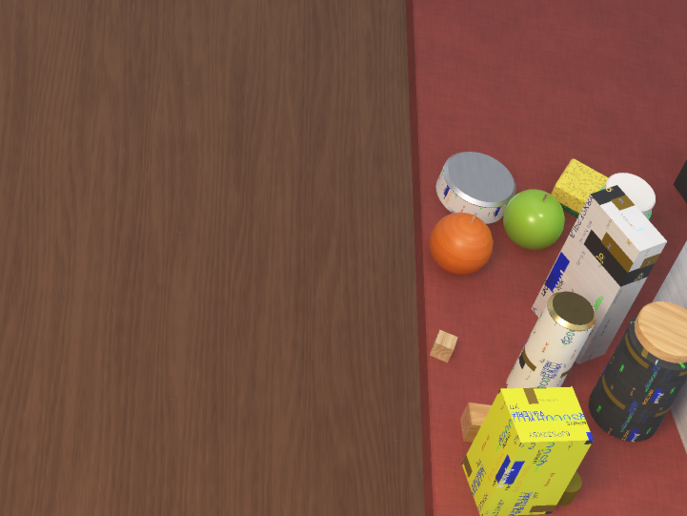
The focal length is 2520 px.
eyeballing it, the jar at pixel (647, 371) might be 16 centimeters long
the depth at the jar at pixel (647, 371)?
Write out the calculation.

Actual size ≈ 15.5 cm
Opposite edges: (610, 435), (683, 308)
Size in the image = √((683 - 610)² + (435 - 308)²) = 146 px
Distance from the camera = focal length × actual size / size in the image = 2520 × 15.5 / 146 = 267.5 cm
